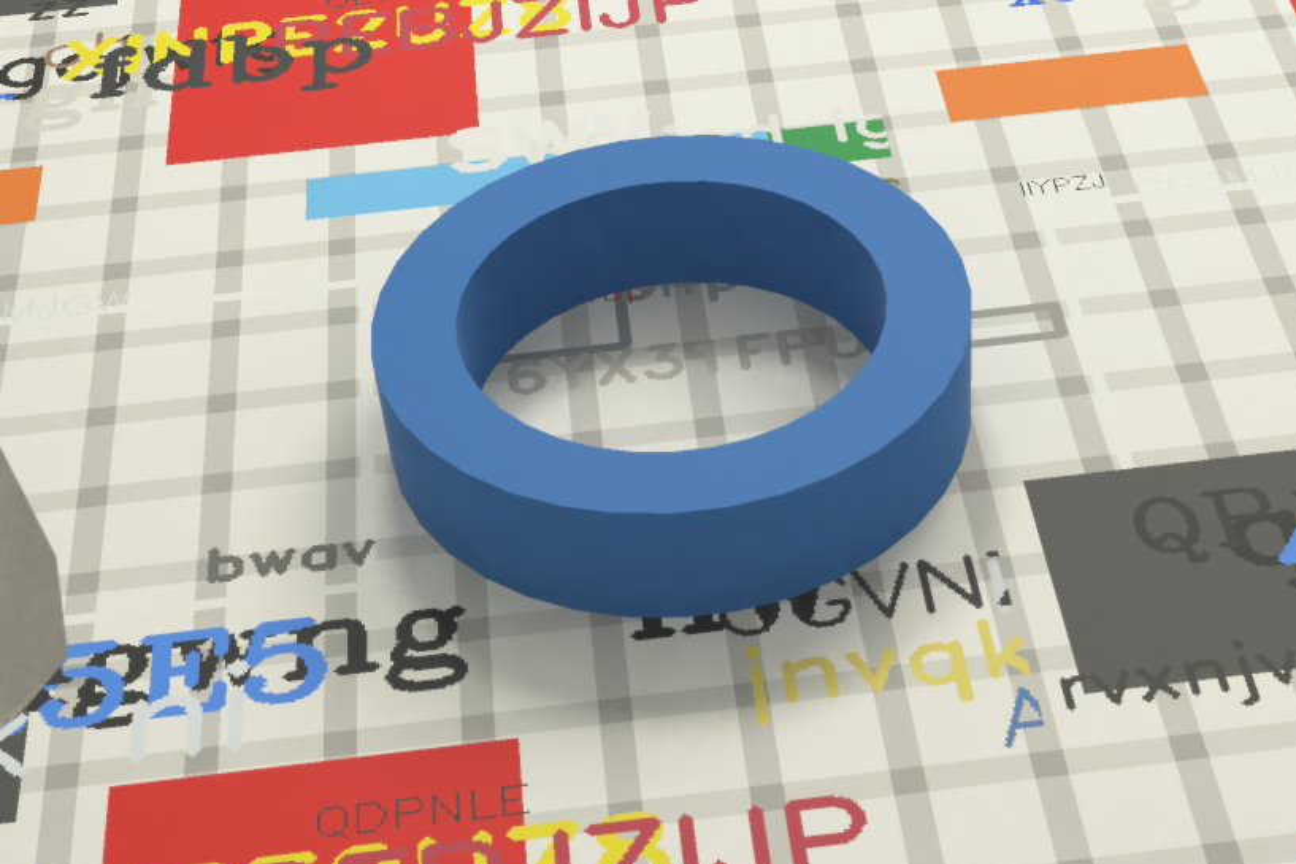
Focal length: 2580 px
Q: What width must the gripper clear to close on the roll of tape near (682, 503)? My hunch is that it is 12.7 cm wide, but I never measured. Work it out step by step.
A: Depth ≈ 44.2 cm
Edges: (375, 376), (970, 376)
Apparent size = 970 − 375 = 595 px
True size = depth × apparent size / focal length = 44.2 × 595 / 2580 = 10.2 cm
